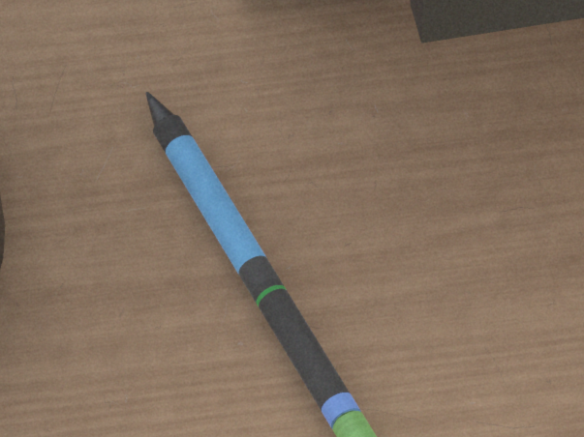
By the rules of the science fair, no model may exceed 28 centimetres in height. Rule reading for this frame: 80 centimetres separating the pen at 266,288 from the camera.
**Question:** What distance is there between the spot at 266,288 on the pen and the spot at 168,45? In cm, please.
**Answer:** ~10.9 centimetres.

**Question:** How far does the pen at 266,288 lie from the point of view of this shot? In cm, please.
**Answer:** 80 centimetres.

